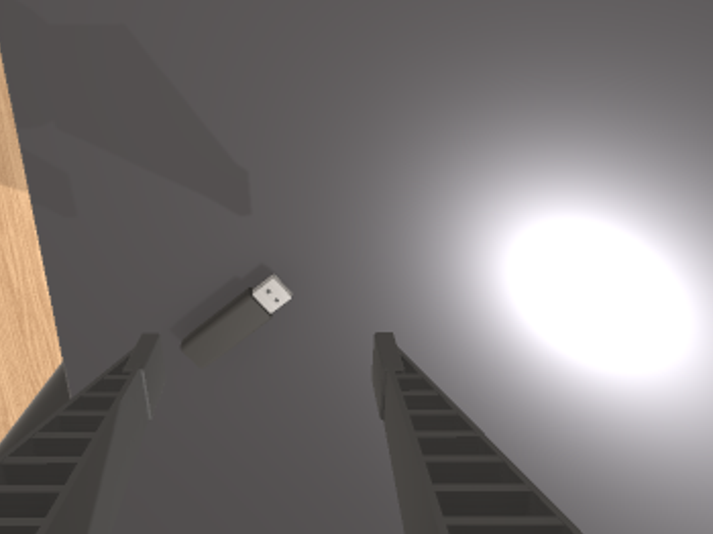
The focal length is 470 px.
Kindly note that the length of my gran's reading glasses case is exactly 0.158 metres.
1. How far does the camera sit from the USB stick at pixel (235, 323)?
0.196 metres.
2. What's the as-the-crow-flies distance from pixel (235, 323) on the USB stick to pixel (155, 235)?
0.049 metres.
